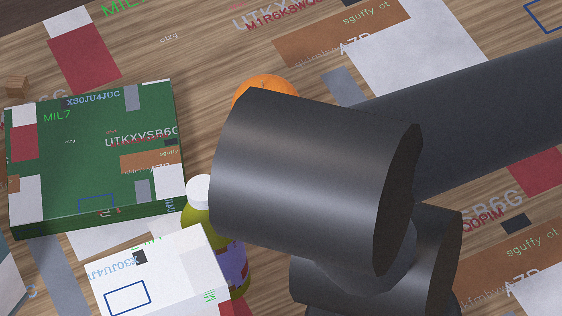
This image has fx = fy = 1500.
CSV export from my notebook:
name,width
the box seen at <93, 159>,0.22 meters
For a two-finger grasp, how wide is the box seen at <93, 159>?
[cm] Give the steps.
True span ≈ 22.0 cm (from the question)
Answer: 22.0 cm
